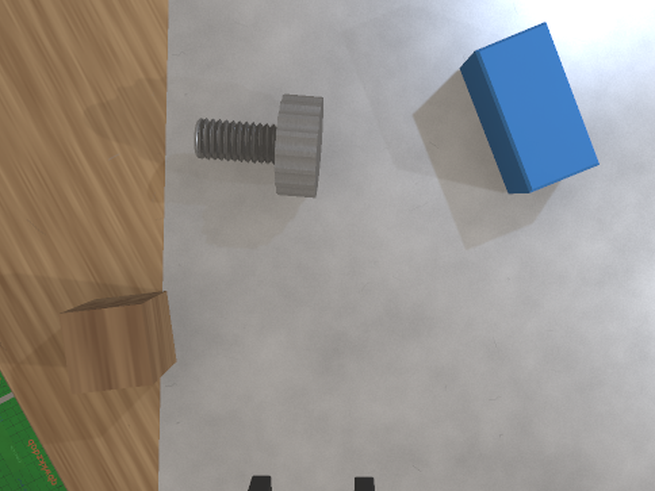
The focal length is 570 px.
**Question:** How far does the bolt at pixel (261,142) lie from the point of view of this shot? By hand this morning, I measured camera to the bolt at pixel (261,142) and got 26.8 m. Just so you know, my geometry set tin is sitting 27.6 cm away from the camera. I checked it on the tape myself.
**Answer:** About 26.8 cm, going by the photo. Is 26.8 m a typo?

